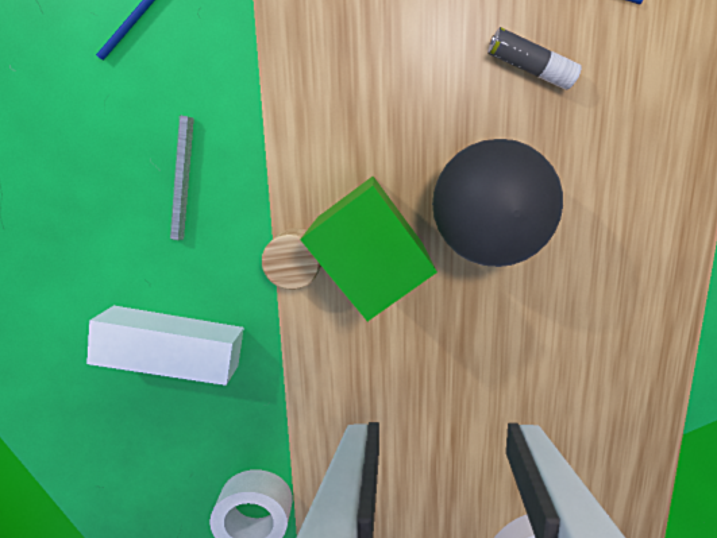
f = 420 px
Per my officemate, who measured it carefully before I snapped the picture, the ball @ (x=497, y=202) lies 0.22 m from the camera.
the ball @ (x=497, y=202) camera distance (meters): 0.22
